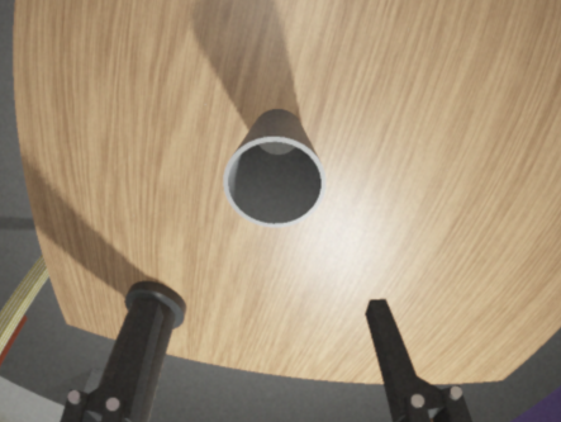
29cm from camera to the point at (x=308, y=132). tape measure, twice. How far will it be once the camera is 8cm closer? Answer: 21cm
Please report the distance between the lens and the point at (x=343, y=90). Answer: 26.7cm
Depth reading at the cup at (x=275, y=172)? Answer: 27.3cm
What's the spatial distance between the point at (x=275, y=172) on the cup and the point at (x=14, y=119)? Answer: 142.3cm
